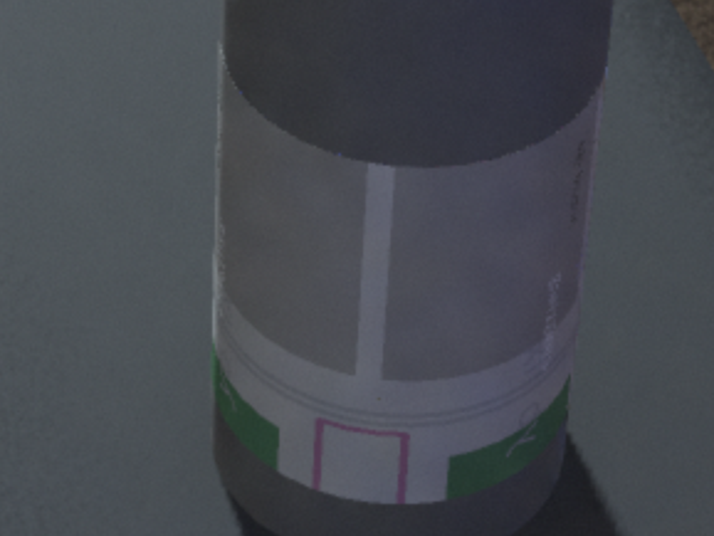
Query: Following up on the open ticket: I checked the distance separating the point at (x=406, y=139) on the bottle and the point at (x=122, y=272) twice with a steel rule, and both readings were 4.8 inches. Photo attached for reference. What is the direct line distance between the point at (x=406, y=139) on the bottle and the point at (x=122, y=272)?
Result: 4.8 inches
